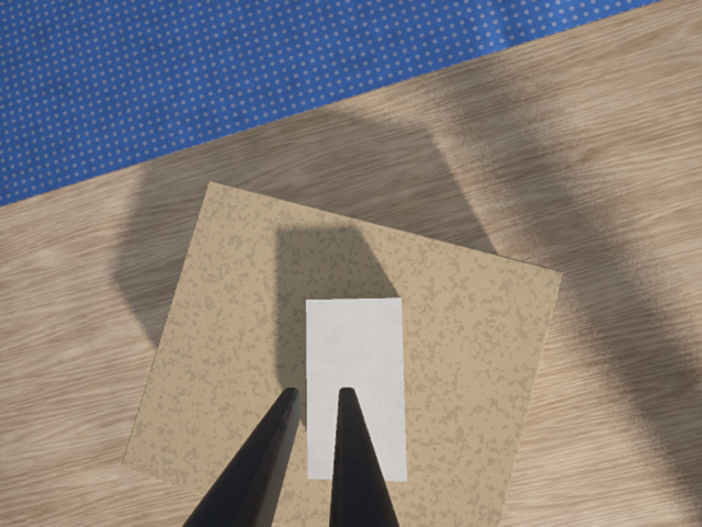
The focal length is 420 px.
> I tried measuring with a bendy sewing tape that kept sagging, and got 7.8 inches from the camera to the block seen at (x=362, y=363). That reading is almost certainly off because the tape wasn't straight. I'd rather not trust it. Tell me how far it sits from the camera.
7.2 inches
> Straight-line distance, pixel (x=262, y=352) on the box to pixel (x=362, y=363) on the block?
2.5 inches
